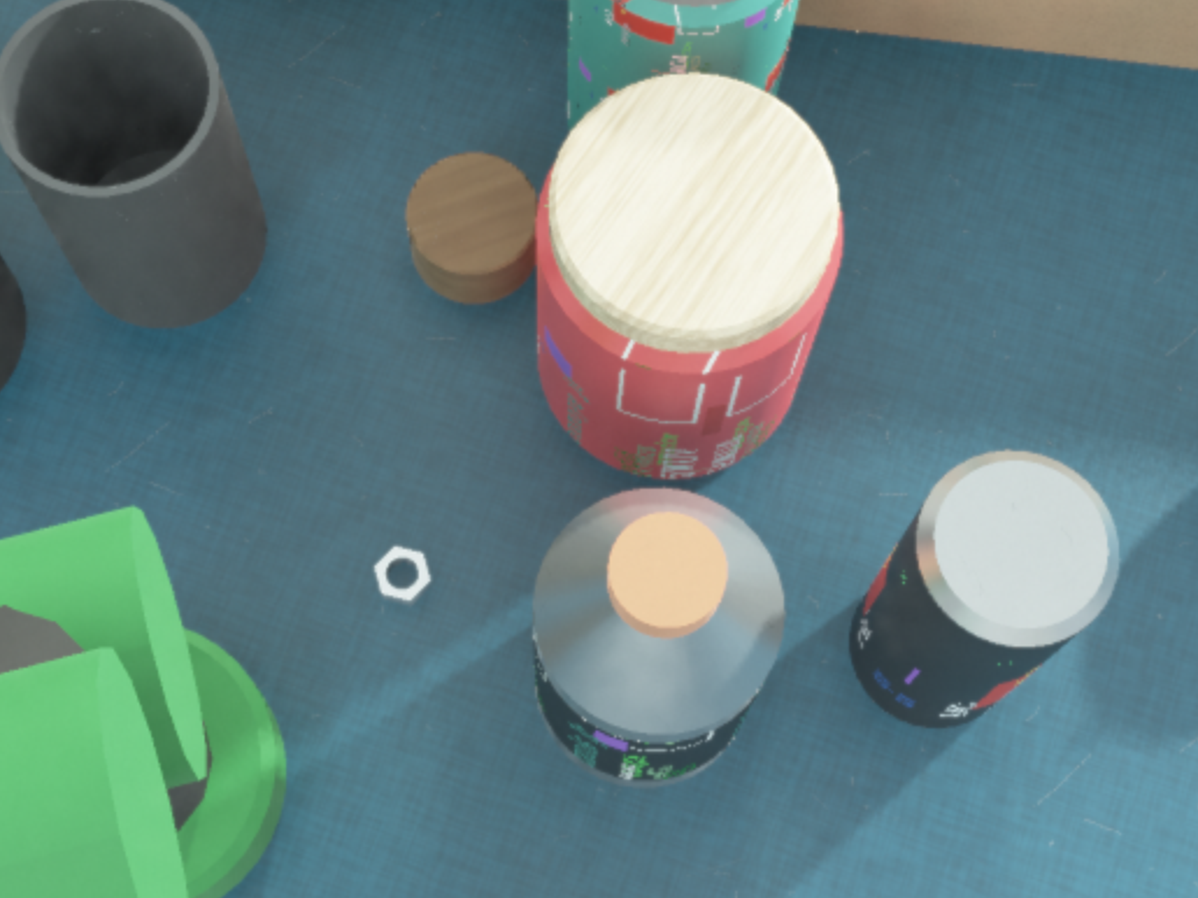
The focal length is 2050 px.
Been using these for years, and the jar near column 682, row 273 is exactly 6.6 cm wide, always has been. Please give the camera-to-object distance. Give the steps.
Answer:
Physical size ≈ 6.6 cm (from the question)
Endpoints: (538, 276), (833, 276)
Size in the image = 833 − 538 = 295 px
Depth = focal length × physical size ÷ size in the image = 2050 × 6.6 ÷ 295 = 45.9 cm
